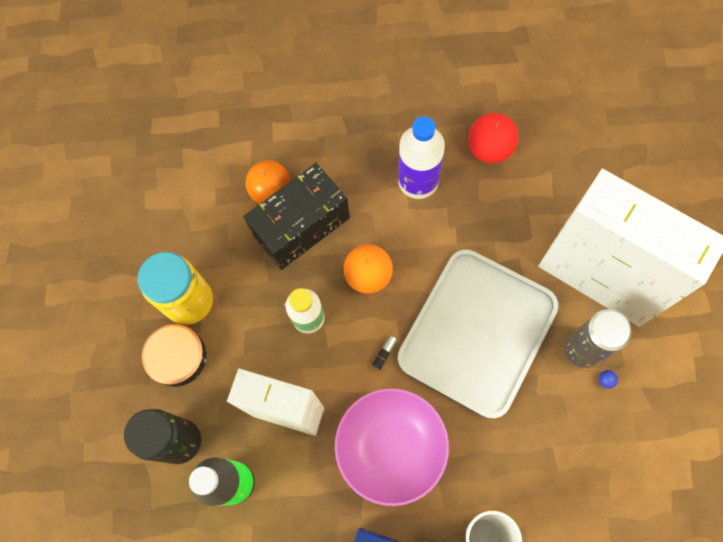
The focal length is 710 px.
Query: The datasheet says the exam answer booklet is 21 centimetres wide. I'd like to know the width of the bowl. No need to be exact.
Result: 15 centimetres
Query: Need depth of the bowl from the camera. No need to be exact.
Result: 97 centimetres
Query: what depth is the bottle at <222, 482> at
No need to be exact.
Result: 82 centimetres
